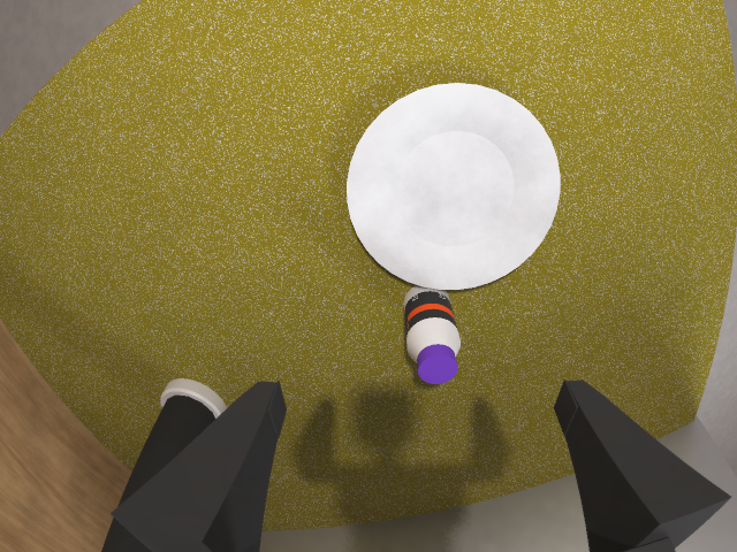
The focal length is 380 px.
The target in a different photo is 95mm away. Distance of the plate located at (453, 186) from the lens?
about 301mm
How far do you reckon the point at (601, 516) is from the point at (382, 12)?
about 318mm
